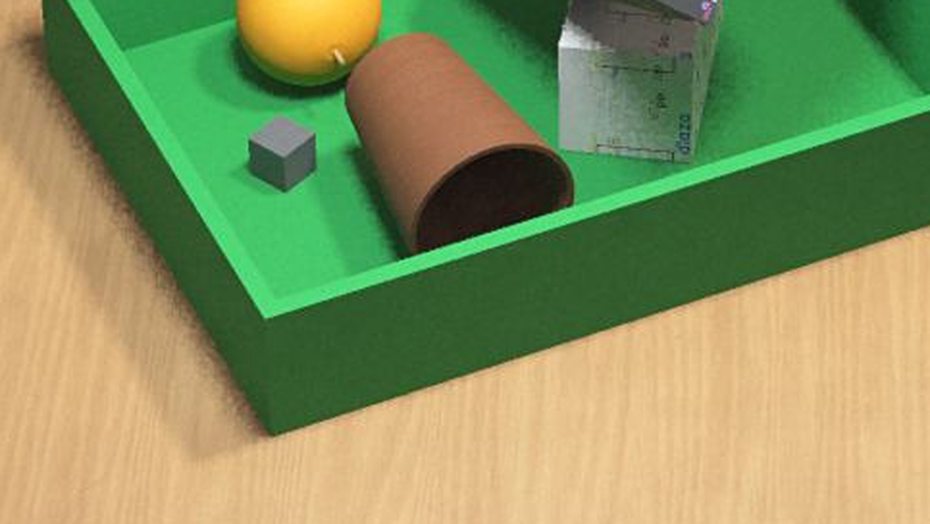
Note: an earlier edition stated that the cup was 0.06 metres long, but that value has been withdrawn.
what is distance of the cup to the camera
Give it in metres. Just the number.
2.41

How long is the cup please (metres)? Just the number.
0.1

